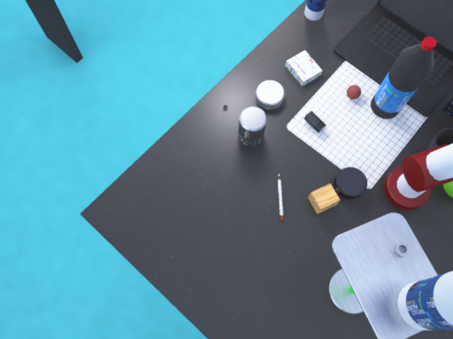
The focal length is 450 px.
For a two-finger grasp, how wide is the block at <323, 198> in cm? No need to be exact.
approximately 7 centimeters
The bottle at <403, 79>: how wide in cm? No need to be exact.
approximately 8 centimeters
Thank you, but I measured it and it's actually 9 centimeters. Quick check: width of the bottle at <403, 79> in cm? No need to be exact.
9 centimeters
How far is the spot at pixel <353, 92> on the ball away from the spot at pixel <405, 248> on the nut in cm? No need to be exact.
approximately 62 centimeters
